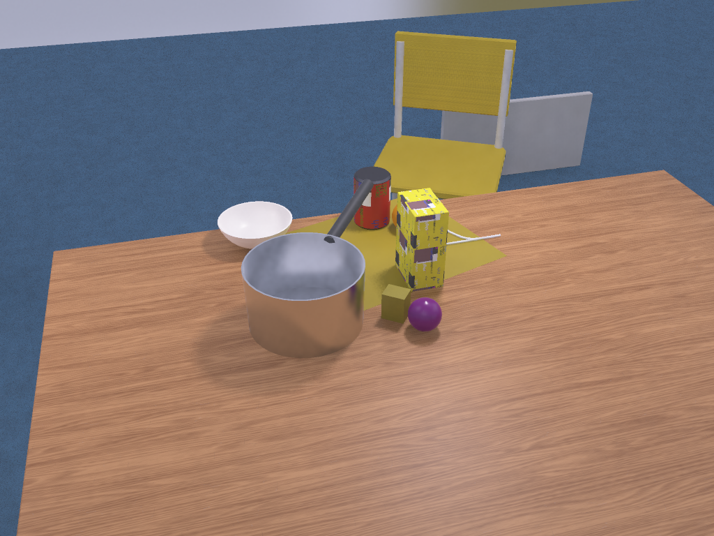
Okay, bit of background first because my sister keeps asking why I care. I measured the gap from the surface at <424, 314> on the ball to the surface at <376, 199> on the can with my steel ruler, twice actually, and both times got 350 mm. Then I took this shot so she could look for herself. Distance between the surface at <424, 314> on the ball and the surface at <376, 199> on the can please 350 mm.
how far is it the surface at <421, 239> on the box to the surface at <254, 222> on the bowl 404 mm.
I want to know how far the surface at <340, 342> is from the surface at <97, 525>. 450 mm.
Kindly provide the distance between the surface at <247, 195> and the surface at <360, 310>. 2295 mm.
